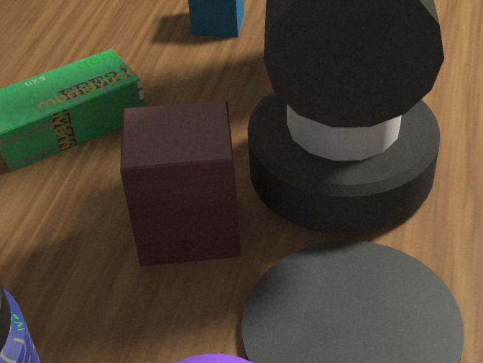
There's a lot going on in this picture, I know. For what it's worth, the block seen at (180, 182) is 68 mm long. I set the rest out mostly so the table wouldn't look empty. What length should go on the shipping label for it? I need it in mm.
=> 68 mm.
